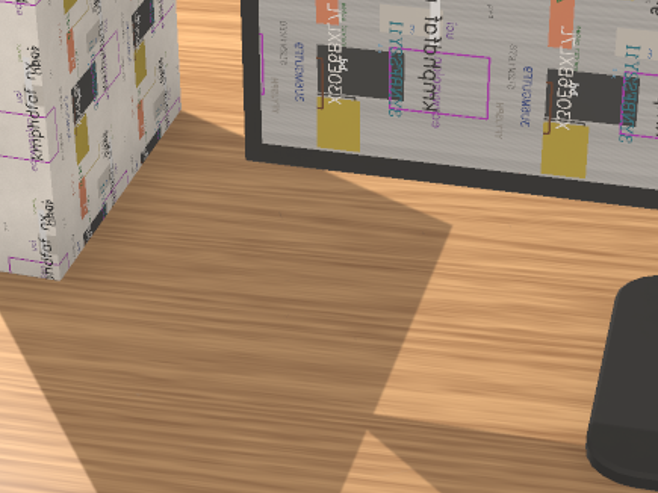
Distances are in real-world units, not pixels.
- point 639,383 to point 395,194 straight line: 22.6 centimetres.
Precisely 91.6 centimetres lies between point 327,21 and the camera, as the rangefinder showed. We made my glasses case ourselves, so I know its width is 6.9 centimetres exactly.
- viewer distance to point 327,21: 91.6 centimetres.
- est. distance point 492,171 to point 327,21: 10.8 centimetres.
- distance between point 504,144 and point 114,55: 26.9 centimetres.
